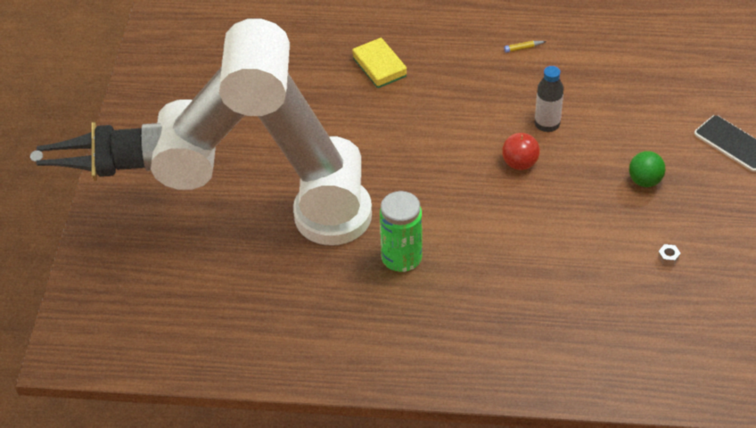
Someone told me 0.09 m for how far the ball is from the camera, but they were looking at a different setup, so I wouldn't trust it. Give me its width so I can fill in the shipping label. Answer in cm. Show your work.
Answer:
Depth: about 255.0 cm
Edge pixels: (634, 181), (659, 156)
Span in the image = sqrt((659 - 634)^2 + (181 - 156)^2) = 35 px
Focal length: about 1400 px
Physical span = depth * span in the image / focal length = 255.0 * 35 / 1400 = 6.4 cm
